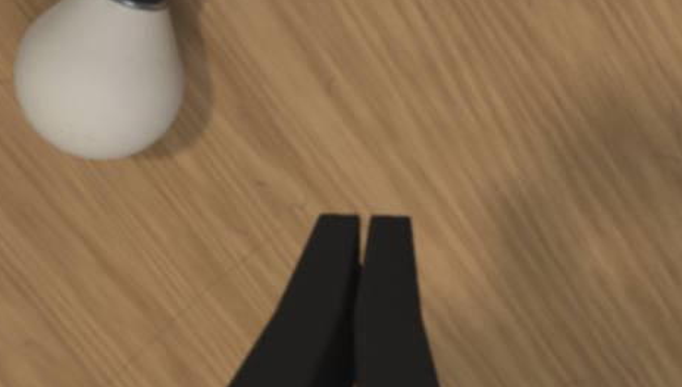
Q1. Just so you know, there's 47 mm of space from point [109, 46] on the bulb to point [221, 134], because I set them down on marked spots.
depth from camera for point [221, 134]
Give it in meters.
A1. 0.281 metres

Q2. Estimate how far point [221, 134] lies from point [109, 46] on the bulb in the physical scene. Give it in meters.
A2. 0.047 metres

